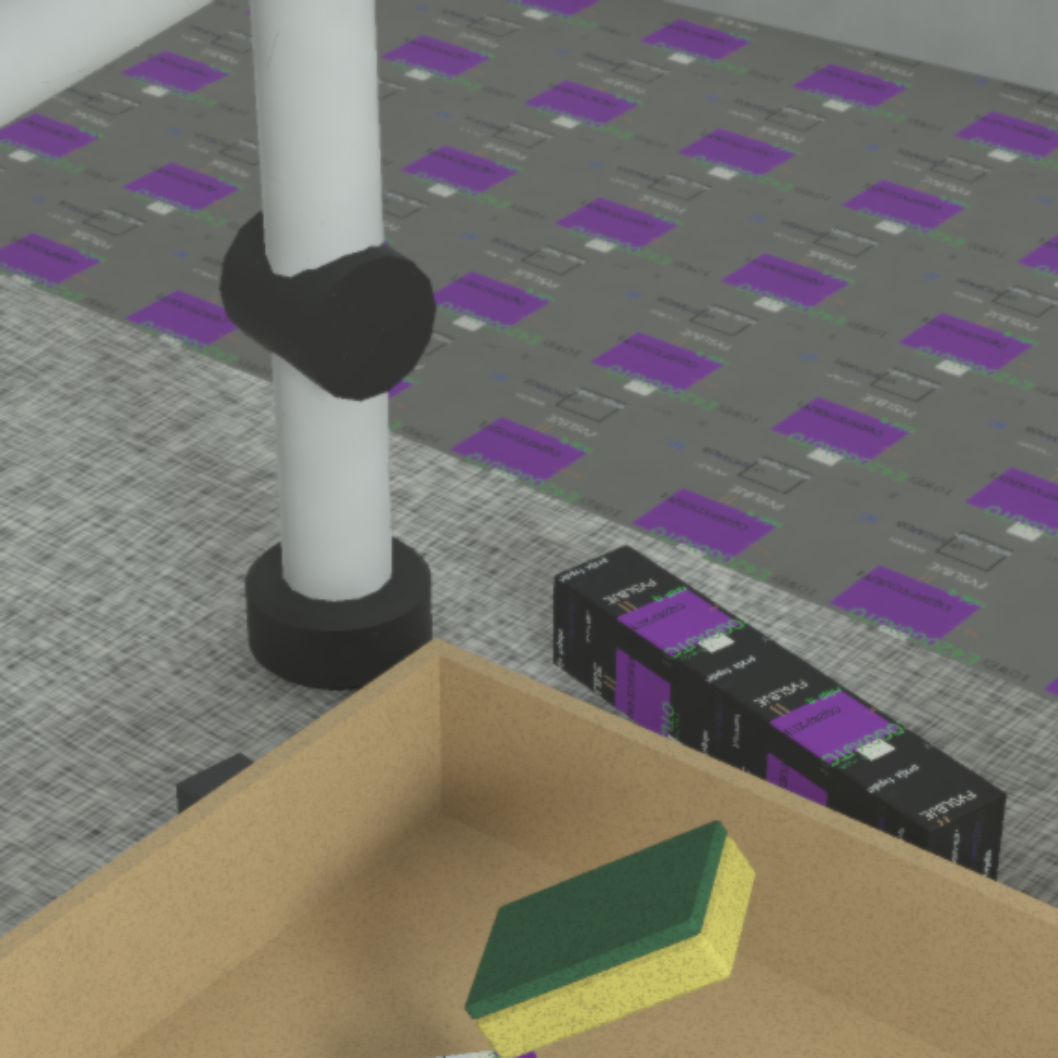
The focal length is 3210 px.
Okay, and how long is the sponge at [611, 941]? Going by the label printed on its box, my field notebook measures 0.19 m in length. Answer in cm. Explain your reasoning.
Distance from the camera ≈ 102.8 cm
Opposite edges: (465, 1001), (750, 887)
Size in pixels = √((750 − 465)² + (1001 − 887)²) = 307 px
Physical size = distance from the camera × size in pixels ÷ focal length = 102.8 × 307 ÷ 3210 = 9.8 cm
